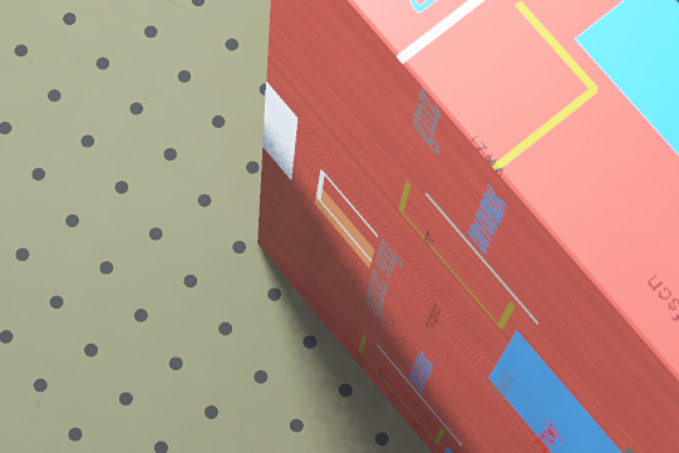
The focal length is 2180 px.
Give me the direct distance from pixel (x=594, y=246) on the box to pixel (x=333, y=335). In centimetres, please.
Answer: Approx. 31.1 cm
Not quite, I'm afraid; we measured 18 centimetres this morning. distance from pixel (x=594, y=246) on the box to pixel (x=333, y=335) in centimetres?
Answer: 18 cm
